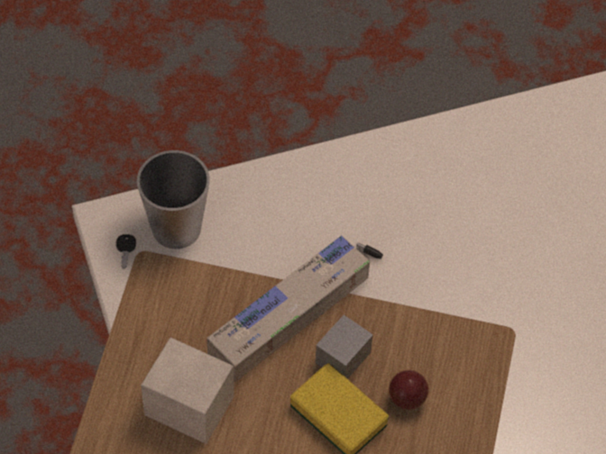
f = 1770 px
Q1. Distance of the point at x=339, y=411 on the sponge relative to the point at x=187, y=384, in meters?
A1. 0.17 m

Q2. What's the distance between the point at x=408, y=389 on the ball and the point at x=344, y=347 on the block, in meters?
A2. 0.08 m

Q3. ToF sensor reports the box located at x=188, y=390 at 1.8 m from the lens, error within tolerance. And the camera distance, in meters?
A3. 1.8 m

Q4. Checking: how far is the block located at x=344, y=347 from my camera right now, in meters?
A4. 1.87 m

